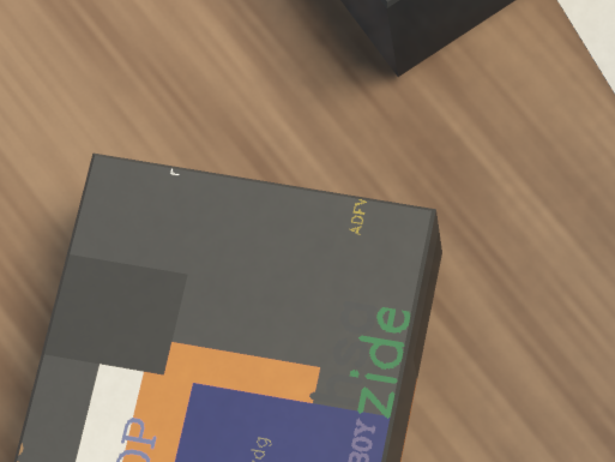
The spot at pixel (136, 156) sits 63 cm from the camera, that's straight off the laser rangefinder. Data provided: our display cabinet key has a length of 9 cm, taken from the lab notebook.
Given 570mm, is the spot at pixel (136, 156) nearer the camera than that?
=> no
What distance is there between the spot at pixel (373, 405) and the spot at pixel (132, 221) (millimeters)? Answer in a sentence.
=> Measured in 3D, the distance from the spot at pixel (373, 405) to the spot at pixel (132, 221) is 79mm.
